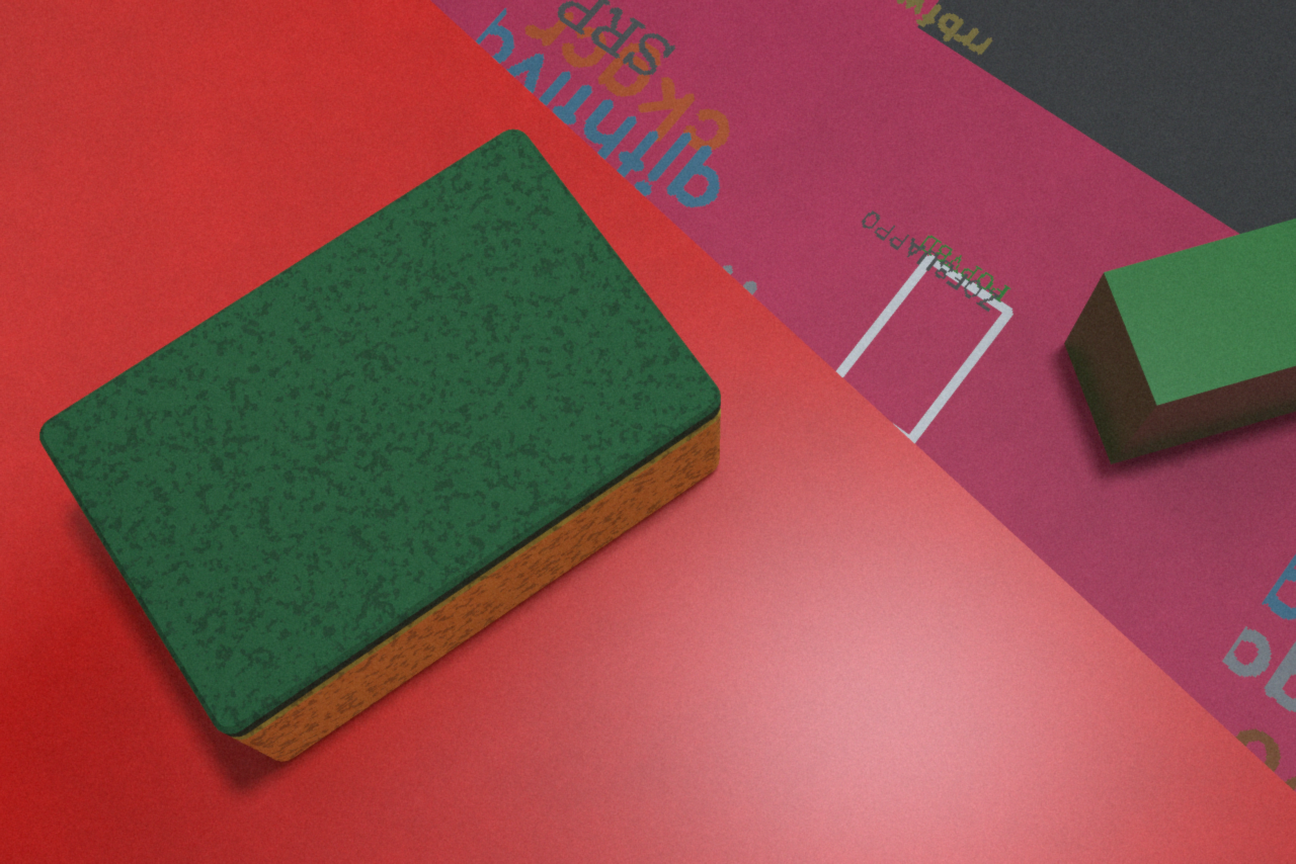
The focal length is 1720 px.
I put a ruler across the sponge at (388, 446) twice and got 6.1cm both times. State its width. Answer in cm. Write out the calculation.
Actual size = 6.1 cm (from the question)
There's nothing to calculate: the width is 6.1 cm.
